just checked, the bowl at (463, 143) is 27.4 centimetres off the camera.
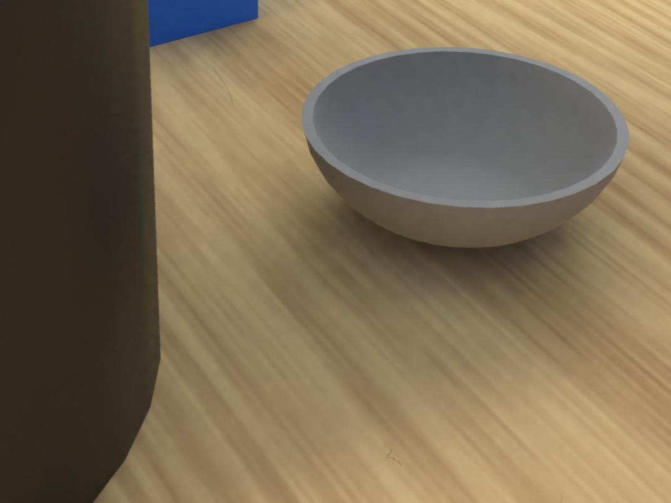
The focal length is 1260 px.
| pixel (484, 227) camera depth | 22.8 centimetres |
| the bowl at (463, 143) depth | 27.4 centimetres |
